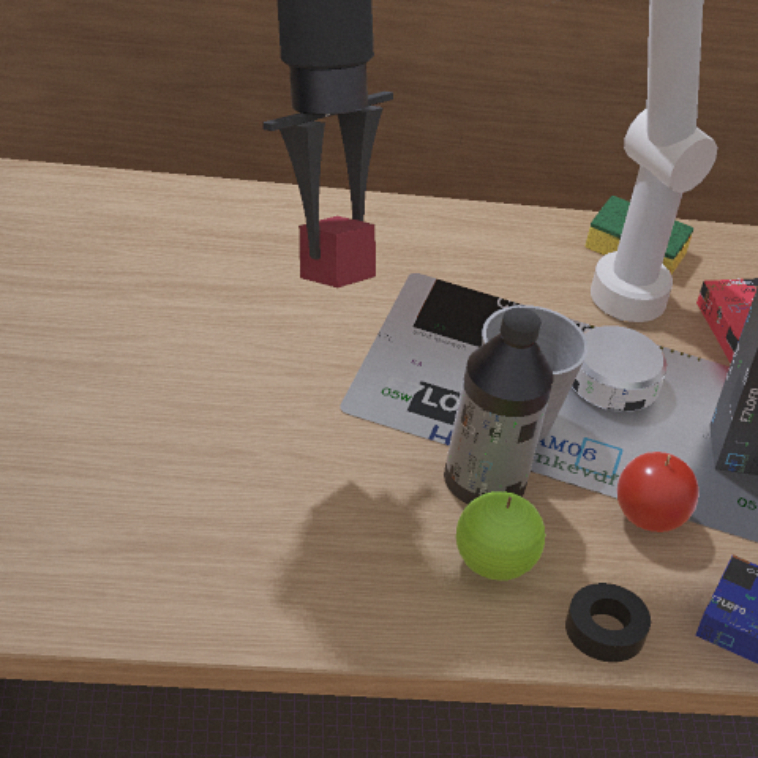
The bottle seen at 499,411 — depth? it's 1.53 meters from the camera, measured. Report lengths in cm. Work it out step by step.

Depth ≈ 153.0 cm (your figure)
No estimate is needed, so the answer is 153.0 cm.
